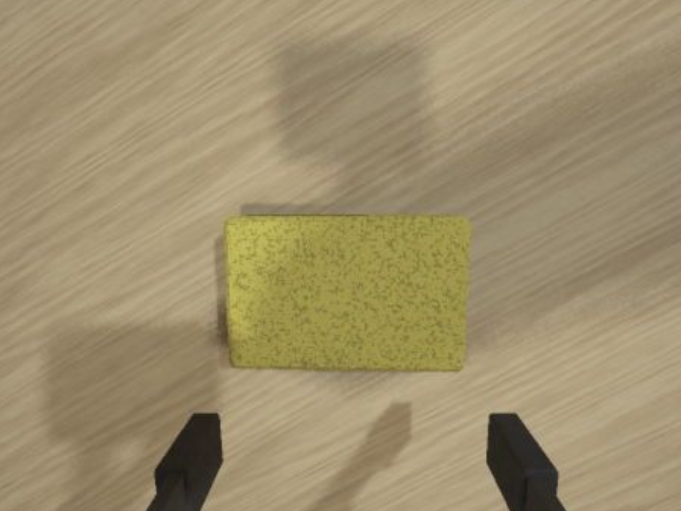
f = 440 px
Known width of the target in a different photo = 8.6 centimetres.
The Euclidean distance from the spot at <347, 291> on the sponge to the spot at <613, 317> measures 13 centimetres.
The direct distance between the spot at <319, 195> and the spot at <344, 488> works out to 15 centimetres.
